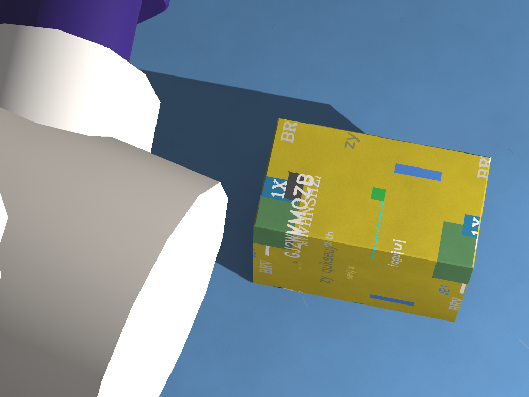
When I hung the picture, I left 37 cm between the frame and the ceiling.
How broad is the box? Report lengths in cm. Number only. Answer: 11.7
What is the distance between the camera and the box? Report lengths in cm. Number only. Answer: 81.3
